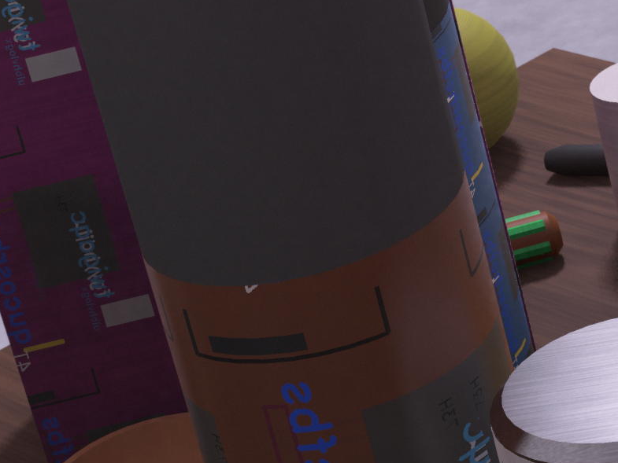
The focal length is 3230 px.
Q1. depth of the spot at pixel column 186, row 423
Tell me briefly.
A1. Estimated at 1066 millimetres.

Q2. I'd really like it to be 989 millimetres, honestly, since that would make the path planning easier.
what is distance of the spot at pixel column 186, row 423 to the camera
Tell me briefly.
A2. Approximately 1066 millimetres.

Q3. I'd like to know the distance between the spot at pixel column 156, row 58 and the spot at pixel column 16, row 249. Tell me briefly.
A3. Just about 268 millimetres.

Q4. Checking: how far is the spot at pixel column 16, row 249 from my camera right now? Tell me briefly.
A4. Roughly 1053 millimetres from the viewpoint.

